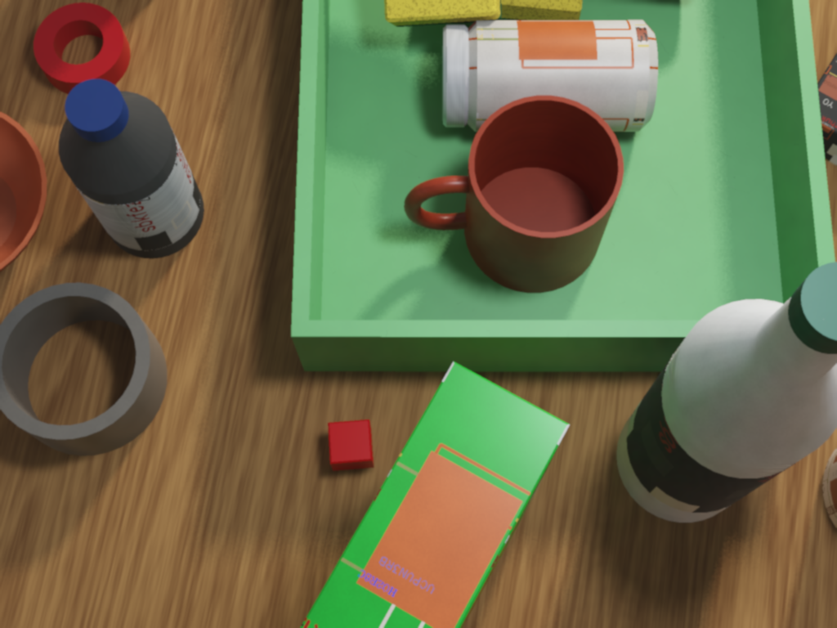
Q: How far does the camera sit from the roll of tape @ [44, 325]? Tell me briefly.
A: The roll of tape @ [44, 325] is at a depth of 0.738 m.
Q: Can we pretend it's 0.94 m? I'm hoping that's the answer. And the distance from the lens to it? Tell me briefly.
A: Along the camera's viewing axis, the roll of tape @ [44, 325] is 0.738 m out.
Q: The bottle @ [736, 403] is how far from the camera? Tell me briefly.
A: The range from the camera to the bottle @ [736, 403] is 0.522 m.
